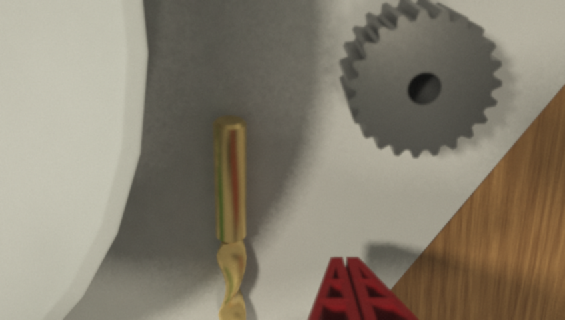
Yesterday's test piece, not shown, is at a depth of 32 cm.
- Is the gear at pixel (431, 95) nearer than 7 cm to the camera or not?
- No
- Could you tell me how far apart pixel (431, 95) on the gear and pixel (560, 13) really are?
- About 4 cm
